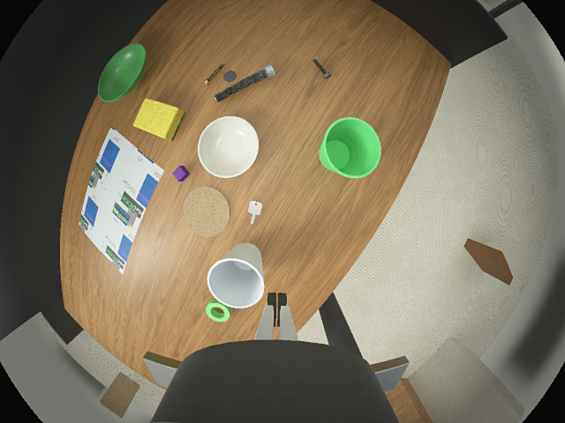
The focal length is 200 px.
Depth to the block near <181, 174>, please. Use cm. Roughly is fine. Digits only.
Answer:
32
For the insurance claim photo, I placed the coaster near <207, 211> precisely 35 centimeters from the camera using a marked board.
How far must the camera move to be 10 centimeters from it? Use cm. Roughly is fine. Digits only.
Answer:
25
